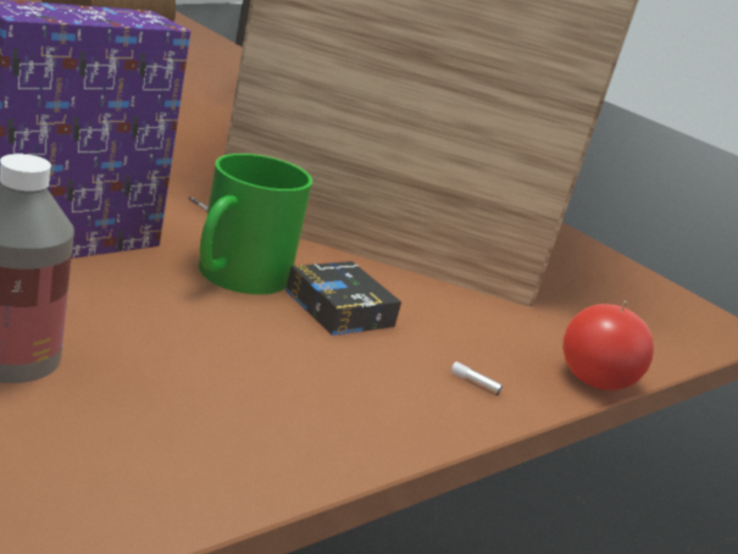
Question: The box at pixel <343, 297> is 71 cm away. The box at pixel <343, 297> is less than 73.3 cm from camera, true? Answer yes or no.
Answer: Yes.

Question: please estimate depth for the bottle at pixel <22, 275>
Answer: 52.1 cm.

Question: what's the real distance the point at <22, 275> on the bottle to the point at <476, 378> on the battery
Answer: 33.5 cm.

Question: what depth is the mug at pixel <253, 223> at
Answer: 70.5 cm.

